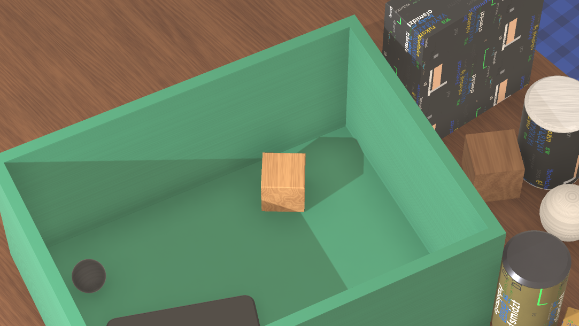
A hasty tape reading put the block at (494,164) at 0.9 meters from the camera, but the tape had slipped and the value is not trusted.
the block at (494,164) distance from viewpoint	1.8 meters.
